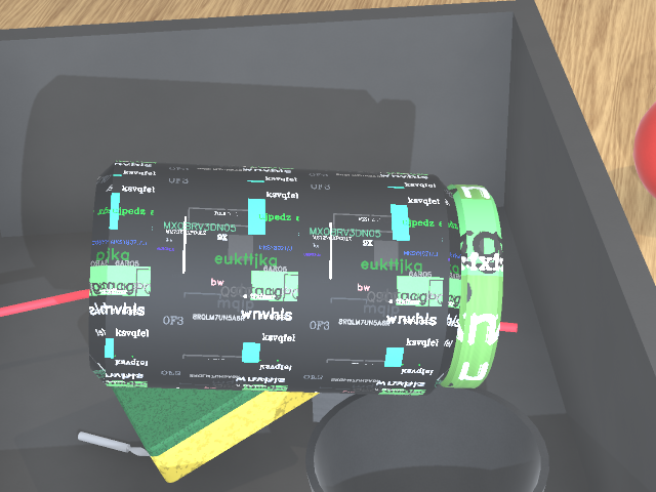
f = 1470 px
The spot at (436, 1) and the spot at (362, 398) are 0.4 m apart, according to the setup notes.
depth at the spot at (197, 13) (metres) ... 0.777
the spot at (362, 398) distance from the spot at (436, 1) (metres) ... 0.4
